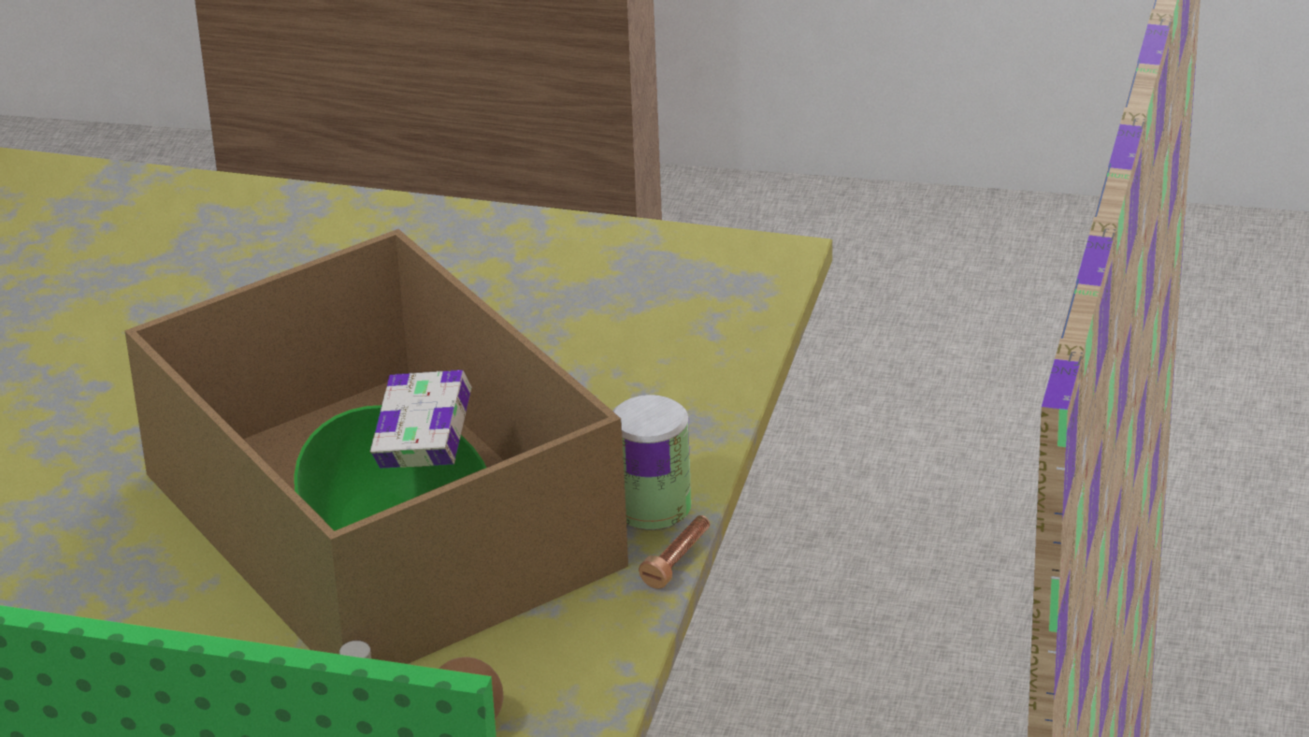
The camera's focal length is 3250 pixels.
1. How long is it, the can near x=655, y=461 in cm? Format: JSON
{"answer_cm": 13}
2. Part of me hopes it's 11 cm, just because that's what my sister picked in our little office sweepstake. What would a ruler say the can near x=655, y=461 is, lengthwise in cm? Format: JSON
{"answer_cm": 13}
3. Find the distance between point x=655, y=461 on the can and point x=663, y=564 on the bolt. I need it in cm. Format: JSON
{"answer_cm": 10}
